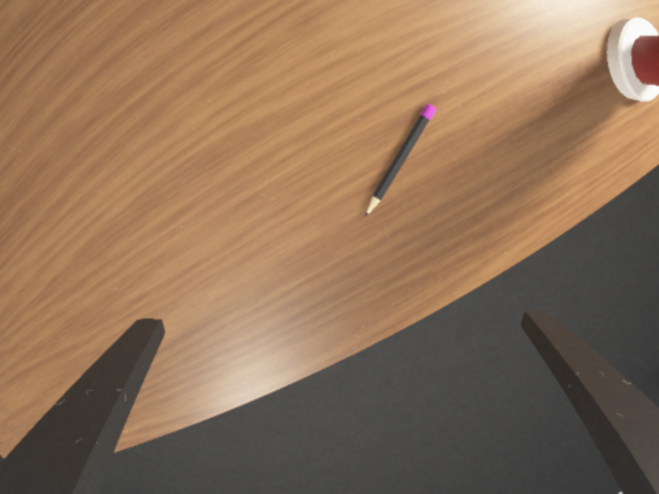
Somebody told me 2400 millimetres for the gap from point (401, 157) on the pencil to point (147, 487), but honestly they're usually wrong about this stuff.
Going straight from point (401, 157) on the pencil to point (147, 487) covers 2067 millimetres.
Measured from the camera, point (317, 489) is 1619 millimetres away.
